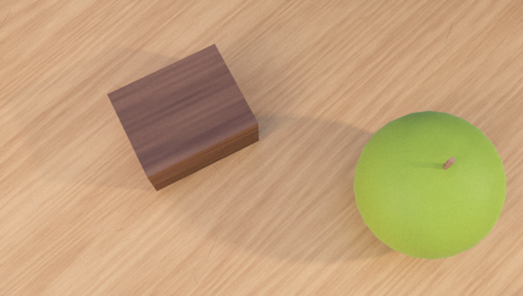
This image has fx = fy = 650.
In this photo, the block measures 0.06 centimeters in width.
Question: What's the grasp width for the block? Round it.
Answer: 0.06 centimeters can't be right. It looks like about 6 centimeters.

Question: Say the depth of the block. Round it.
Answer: 31 centimeters

